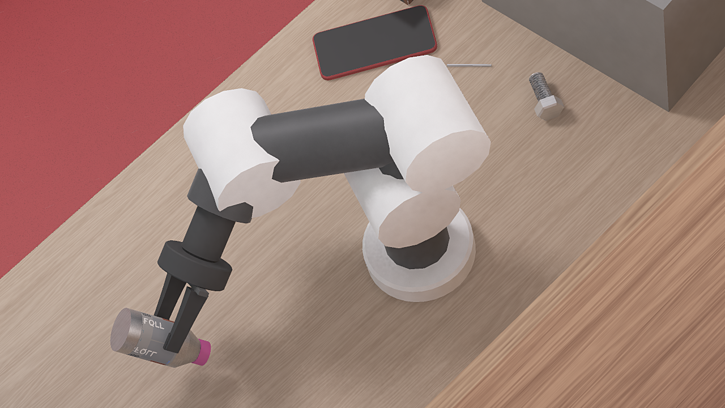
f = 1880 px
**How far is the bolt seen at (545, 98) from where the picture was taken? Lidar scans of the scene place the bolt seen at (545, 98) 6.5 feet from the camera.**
6.5 feet

